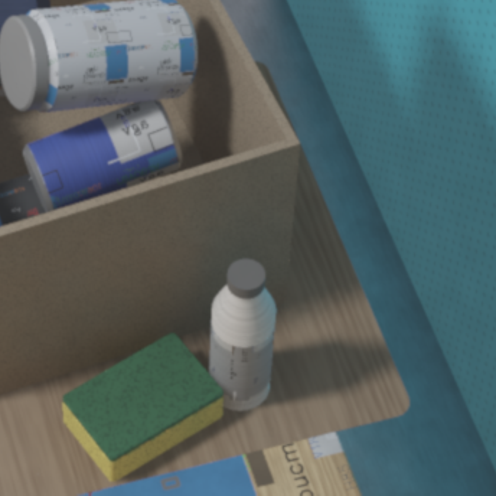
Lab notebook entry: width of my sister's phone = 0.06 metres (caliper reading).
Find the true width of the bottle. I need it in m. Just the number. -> 0.05
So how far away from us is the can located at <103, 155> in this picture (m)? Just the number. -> 1.82
